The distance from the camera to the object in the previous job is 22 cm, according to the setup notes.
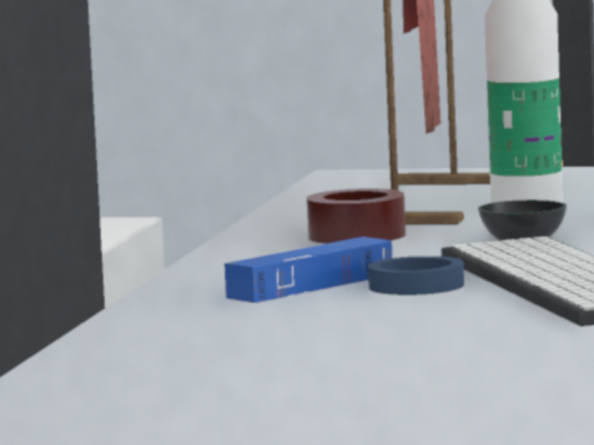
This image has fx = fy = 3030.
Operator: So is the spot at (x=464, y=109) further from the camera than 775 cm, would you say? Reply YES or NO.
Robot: NO
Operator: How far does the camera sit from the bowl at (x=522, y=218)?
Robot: 339 cm
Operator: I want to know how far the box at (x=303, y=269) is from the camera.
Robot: 318 cm
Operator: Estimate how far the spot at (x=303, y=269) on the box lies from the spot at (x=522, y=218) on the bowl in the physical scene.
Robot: 33 cm
